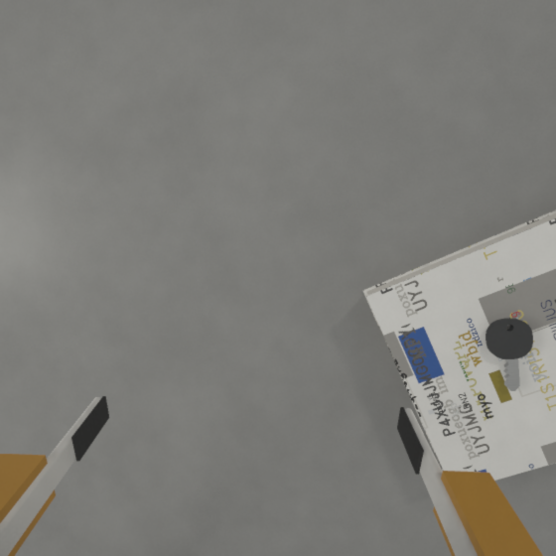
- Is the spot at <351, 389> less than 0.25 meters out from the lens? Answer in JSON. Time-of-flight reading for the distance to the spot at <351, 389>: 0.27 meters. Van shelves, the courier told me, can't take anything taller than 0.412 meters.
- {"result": false}
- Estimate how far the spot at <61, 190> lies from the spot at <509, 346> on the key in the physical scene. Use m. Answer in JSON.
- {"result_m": 0.354}
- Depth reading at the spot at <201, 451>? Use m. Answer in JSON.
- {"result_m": 0.296}
